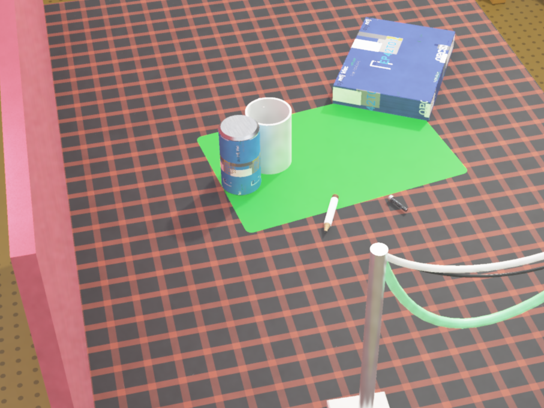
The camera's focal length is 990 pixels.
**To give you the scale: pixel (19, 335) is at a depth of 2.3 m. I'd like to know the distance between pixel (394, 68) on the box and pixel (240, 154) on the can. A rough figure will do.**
0.4 m

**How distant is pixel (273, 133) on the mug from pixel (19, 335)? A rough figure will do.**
1 m

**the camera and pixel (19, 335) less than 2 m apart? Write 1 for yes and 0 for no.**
0

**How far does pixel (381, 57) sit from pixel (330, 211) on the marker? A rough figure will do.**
0.4 m

